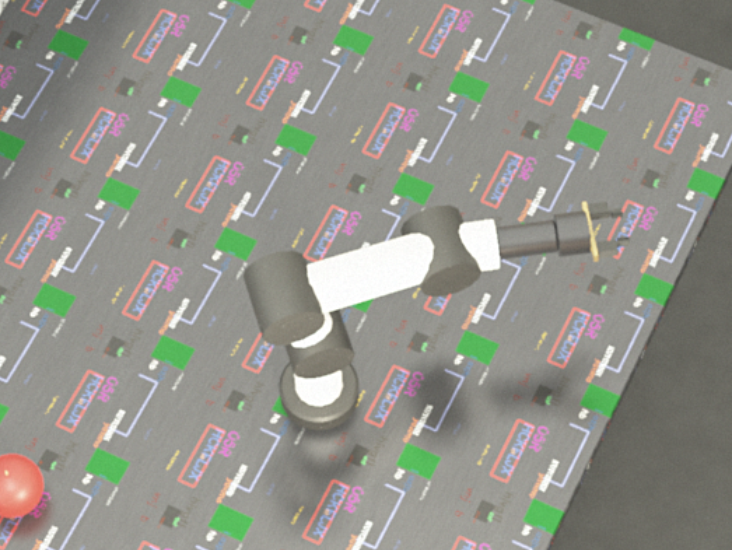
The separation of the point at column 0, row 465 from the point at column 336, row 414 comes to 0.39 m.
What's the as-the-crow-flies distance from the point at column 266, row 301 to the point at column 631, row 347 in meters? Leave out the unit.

0.52

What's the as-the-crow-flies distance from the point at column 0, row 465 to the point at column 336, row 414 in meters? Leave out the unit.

0.39

